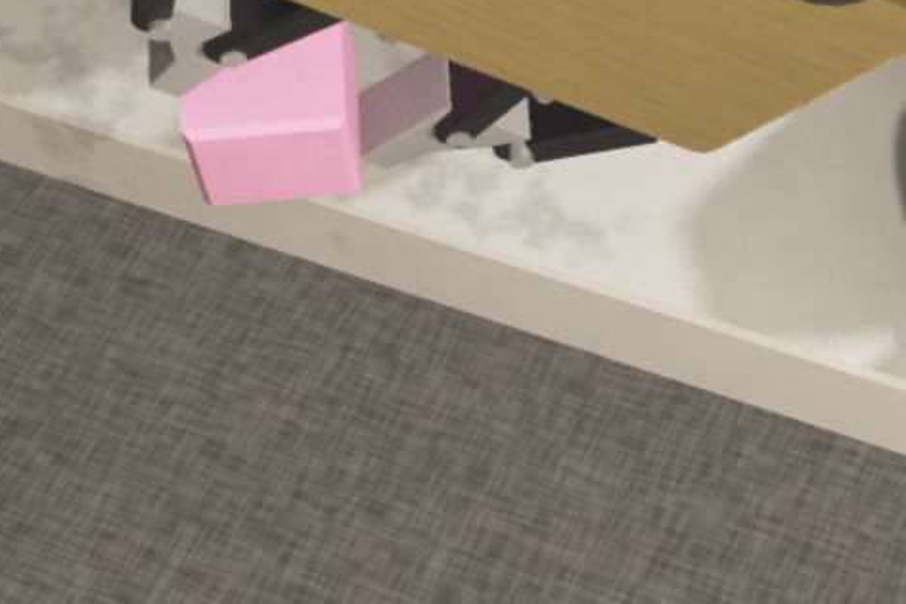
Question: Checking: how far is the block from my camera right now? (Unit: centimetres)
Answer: 49.7 cm

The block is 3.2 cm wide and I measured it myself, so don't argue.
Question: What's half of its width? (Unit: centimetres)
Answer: 1.6 cm

